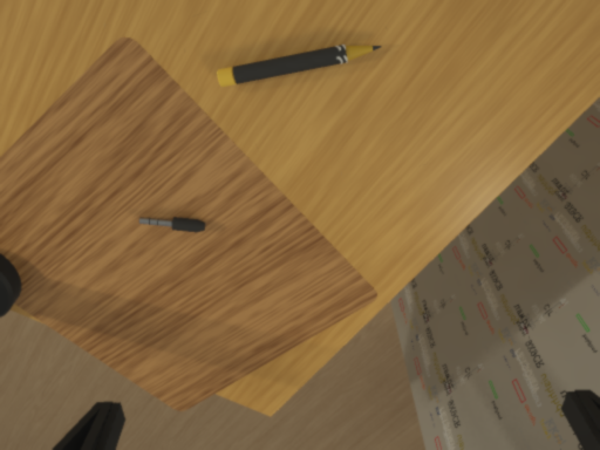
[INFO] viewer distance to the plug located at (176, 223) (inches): 17.6
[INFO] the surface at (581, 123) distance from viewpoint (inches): 32
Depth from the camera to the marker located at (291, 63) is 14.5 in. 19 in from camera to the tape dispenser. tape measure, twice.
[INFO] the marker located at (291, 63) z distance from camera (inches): 14.5
